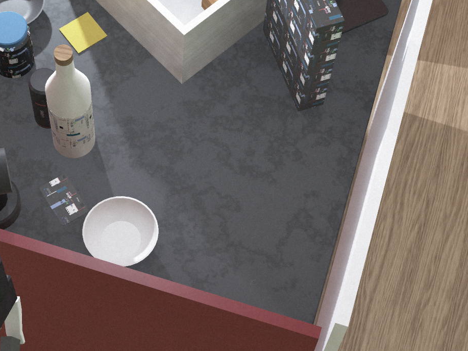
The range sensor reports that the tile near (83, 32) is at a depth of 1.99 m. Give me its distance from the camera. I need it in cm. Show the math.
Depth ≈ 199.0 cm (your figure)
No estimate is needed, so the answer is 199.0 cm.
